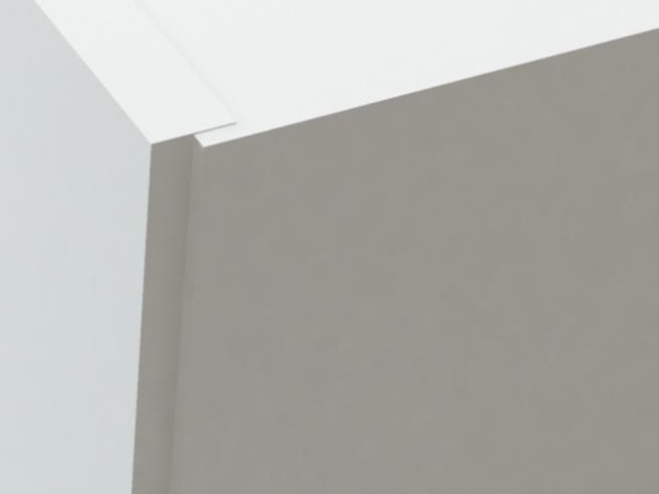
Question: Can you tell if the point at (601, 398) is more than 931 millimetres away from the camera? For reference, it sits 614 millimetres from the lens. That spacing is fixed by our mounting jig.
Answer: No

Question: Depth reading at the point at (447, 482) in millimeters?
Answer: 605 millimetres

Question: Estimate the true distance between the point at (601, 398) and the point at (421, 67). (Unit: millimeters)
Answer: 104 millimetres

